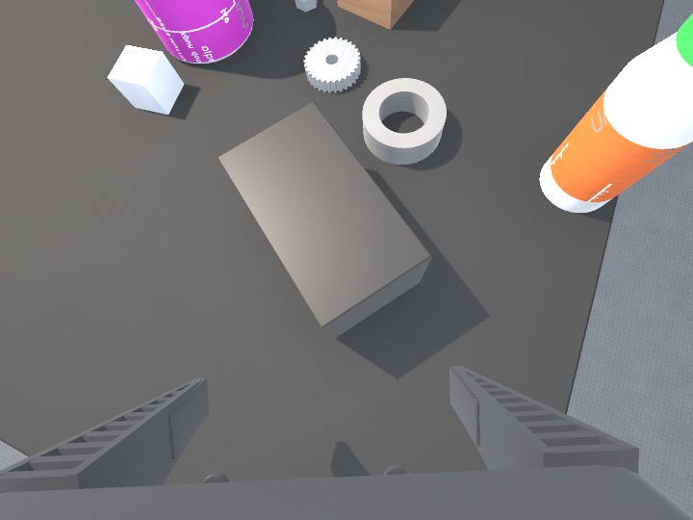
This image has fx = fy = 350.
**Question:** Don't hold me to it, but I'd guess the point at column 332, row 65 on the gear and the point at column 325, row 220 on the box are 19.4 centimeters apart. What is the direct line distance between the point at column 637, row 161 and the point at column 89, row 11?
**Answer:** around 41.7 centimeters

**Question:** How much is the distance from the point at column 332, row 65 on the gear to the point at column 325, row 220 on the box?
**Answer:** around 14.6 centimeters

